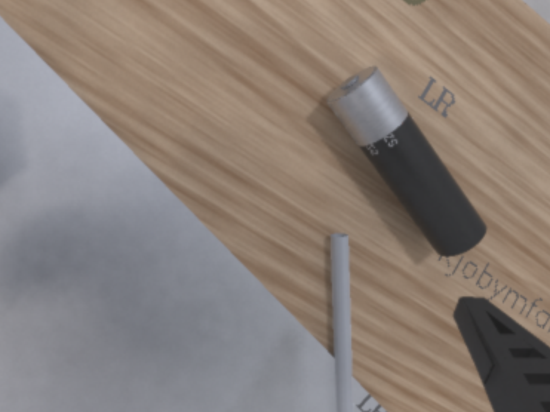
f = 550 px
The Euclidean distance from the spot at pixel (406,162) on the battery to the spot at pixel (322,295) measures 5cm.
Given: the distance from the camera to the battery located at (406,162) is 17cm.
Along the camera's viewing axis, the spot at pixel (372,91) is 16cm out.
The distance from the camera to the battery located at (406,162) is 17cm.
